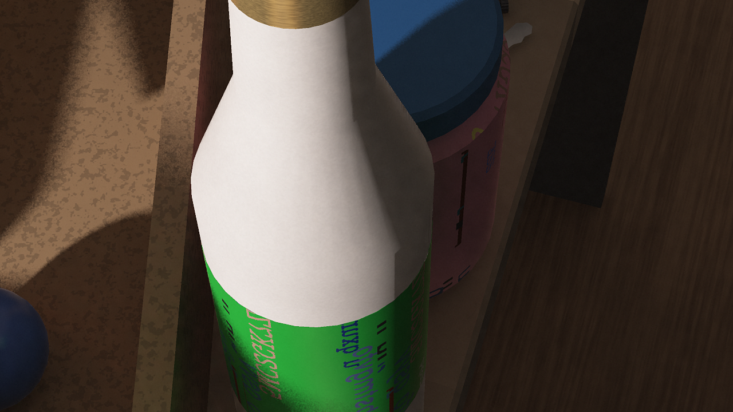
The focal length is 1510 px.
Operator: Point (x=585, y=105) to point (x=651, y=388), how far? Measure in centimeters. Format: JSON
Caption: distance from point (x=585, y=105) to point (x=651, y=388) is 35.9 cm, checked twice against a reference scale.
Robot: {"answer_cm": 35.9}
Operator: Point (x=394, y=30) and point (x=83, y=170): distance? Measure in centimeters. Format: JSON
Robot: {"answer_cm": 20.2}
